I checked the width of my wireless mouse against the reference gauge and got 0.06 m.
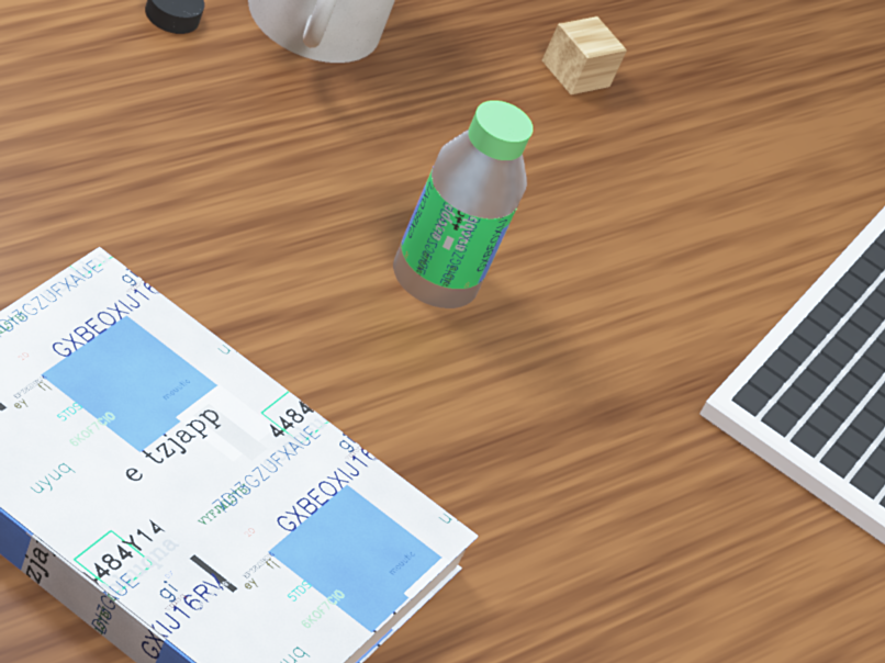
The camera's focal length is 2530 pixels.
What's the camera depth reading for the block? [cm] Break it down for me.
Physical span ≈ 4.2 cm
Opposite edges: (557, 78), (611, 32)
Span in the image = √((611 - 557)² + (78 - 32)²) = 71 px
Distance = focal length · physical span / span in the image = 2530 · 4.2 / 71 = 149.7 cm
